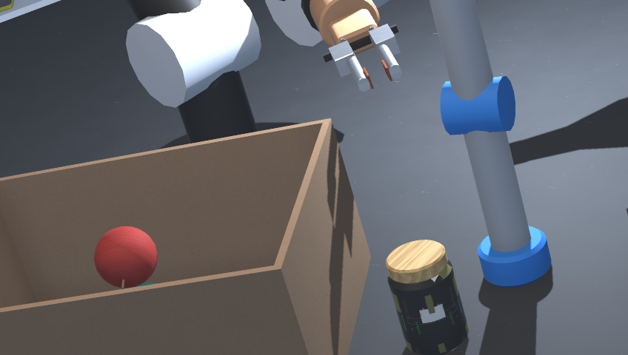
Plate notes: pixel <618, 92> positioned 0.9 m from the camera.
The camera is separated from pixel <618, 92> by 0.9 m.
